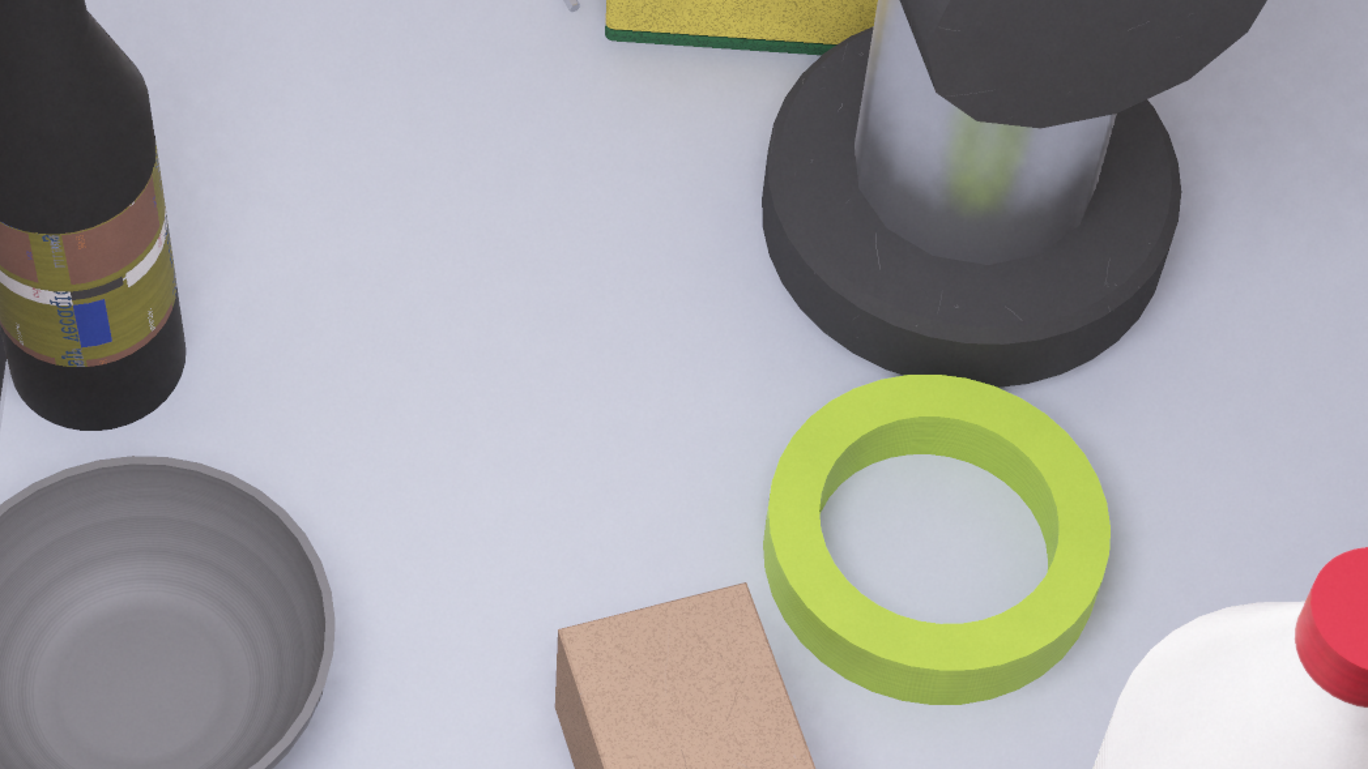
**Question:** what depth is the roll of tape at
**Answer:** 102.1 centimetres

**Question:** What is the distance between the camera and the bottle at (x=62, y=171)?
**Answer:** 92.7 centimetres

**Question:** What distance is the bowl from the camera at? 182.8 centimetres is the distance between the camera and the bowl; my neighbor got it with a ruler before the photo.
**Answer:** 182.8 centimetres

